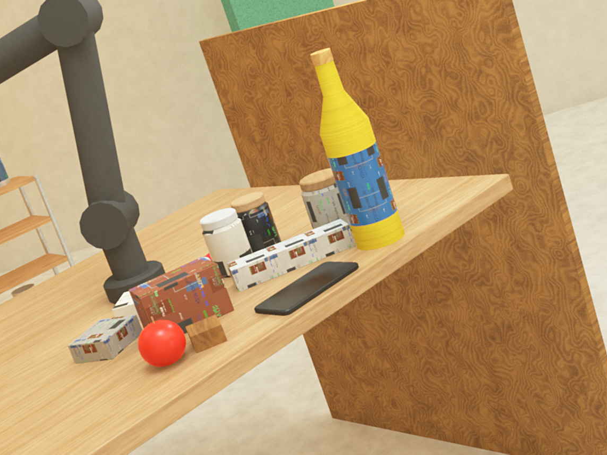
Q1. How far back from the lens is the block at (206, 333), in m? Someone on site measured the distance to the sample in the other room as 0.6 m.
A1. 1.36 m

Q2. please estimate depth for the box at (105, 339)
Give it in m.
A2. 1.44 m

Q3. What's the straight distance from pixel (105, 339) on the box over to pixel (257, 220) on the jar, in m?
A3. 0.35 m

